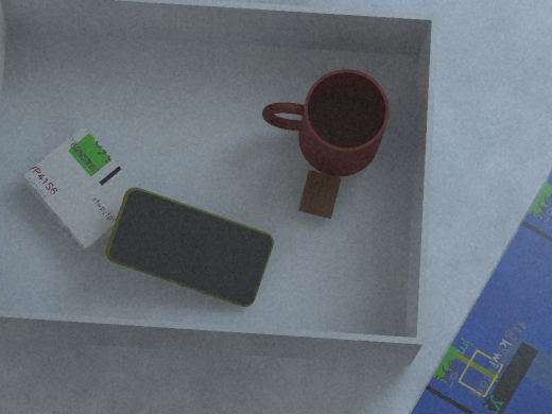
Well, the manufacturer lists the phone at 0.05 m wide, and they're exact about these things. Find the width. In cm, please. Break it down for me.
Actual size = 5.0 cm (as stated)
There's nothing to calculate: the width is 5.0 cm.
